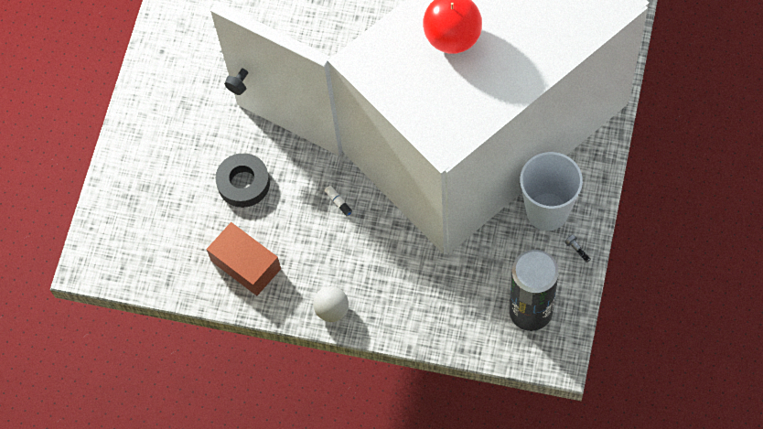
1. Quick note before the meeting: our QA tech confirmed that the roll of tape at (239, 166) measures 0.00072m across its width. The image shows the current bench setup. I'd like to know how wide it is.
It looks closer to 0.06m, so I'd double-check that 0.00072m.
